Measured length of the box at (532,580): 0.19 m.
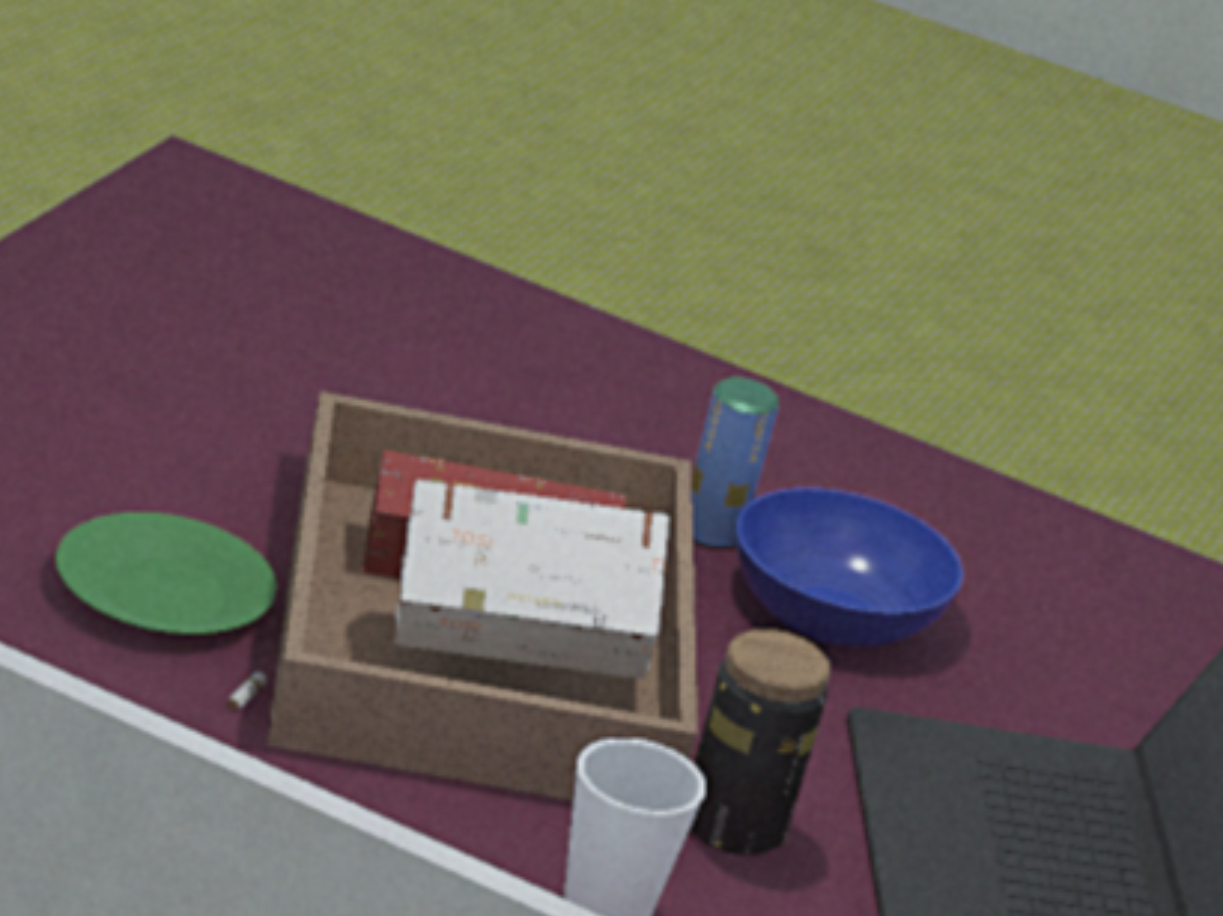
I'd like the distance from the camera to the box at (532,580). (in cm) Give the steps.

Actual size = 19.0 cm (as stated)
Edges: (403, 562), (657, 598)
Size in pixels = sqrt((657 - 403)**2 + (598 - 562)**2) = 257 px
Focal length ~ 4130 px
Distance = focal length * actual size / size in pixels = 4130 * 19.0 / 257 = 305.3 cm
